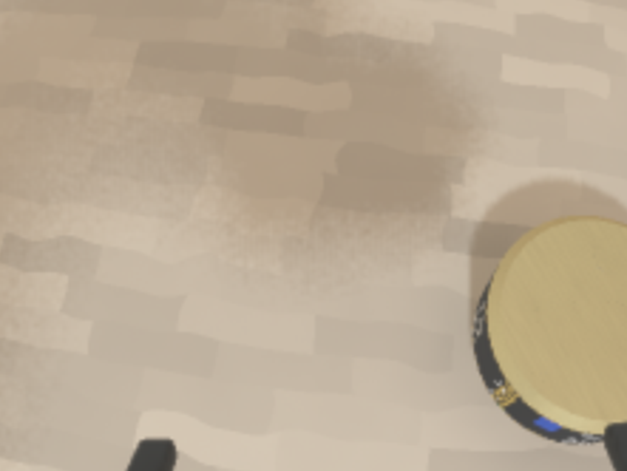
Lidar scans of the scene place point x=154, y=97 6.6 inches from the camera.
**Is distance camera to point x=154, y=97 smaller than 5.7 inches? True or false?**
False.

